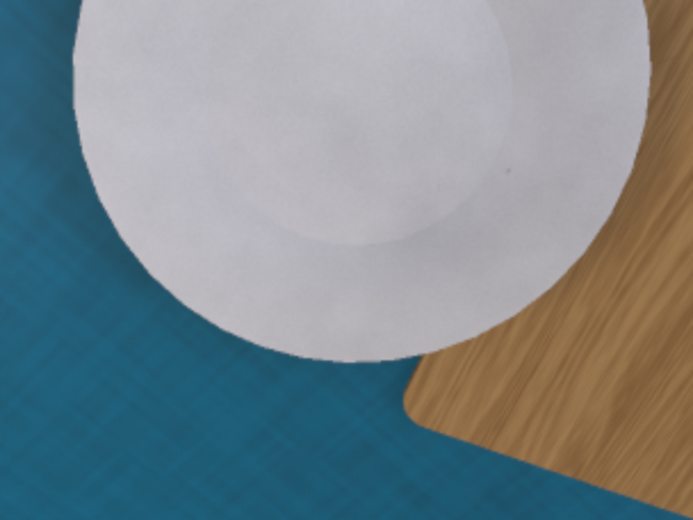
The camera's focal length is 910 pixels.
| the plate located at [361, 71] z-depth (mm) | 256 |
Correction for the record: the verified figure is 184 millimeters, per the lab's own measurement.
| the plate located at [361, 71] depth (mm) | 184 |
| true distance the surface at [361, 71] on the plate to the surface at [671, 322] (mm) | 91 |
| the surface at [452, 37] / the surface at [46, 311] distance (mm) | 108 |
